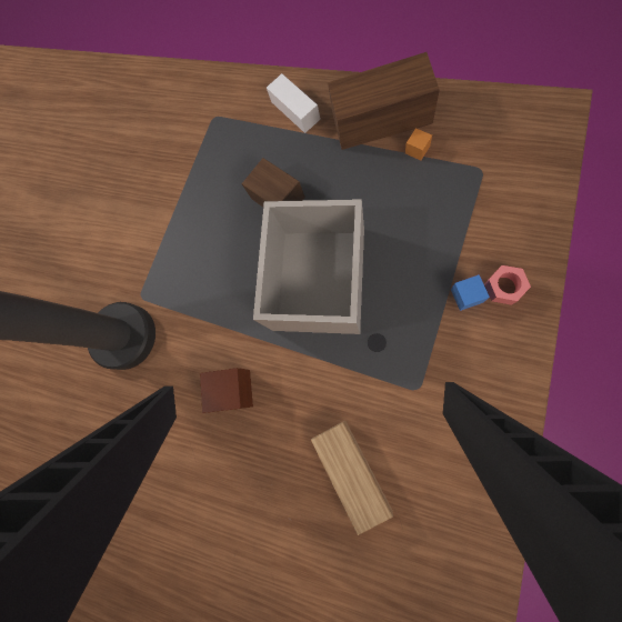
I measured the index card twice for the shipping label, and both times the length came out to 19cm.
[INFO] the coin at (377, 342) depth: 46.4cm
